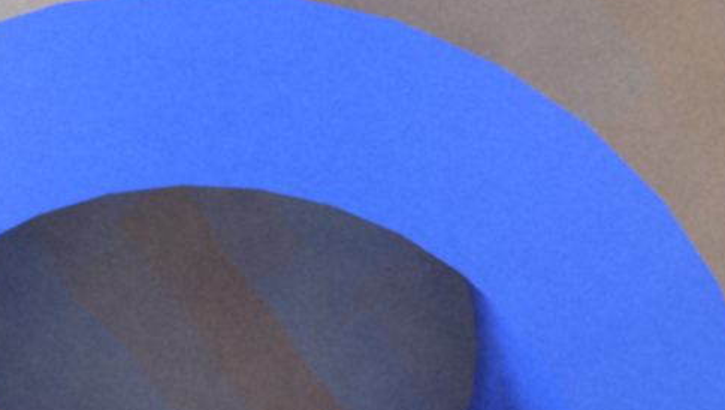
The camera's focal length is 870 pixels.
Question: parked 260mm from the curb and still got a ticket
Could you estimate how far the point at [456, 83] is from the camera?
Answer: 75mm or so.

